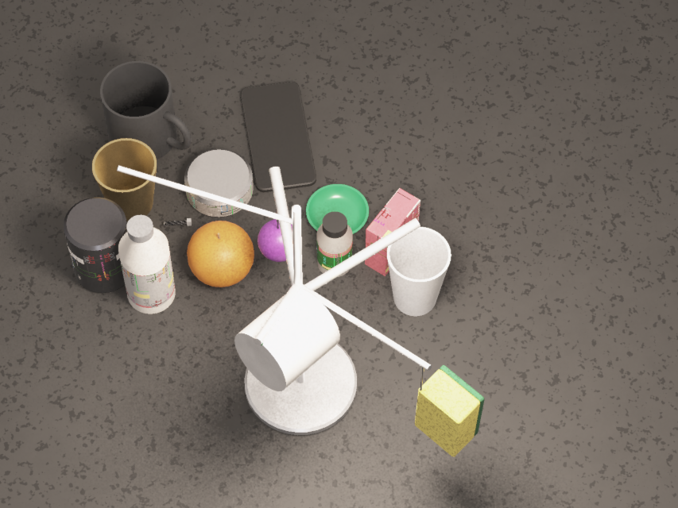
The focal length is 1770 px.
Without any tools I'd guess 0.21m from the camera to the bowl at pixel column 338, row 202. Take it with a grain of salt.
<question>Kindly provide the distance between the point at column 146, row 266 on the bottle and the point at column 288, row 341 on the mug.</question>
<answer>Around 0.28m.</answer>
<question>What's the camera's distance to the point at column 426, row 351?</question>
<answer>Around 2.12m.</answer>
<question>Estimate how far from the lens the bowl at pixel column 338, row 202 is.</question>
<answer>Around 2.22m.</answer>
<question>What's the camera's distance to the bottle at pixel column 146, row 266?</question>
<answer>Around 2.05m.</answer>
